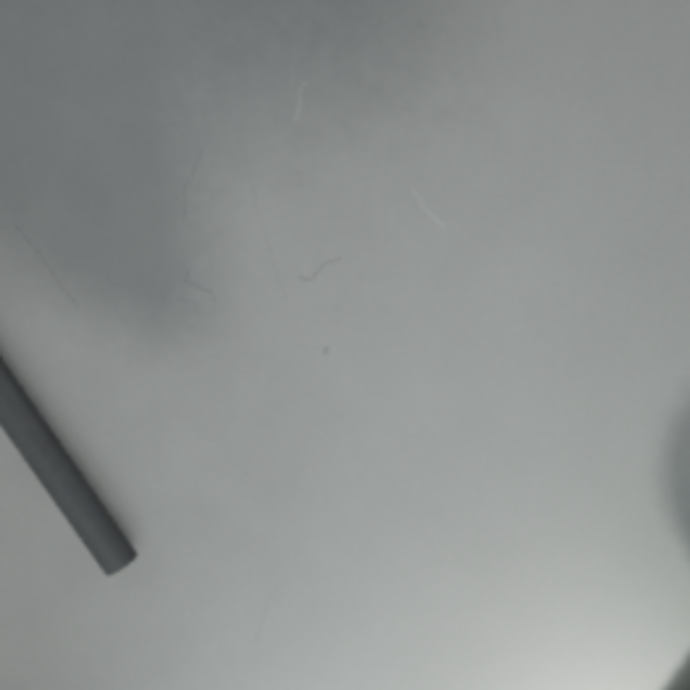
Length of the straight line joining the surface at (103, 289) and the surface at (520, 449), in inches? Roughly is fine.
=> 3 in
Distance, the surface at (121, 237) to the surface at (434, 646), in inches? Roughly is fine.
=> 3 in
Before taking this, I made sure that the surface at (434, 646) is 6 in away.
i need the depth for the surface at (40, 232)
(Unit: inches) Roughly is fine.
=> 6 in
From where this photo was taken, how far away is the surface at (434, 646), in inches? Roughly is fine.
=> 6 in
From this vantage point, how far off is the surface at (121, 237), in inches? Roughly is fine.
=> 6 in
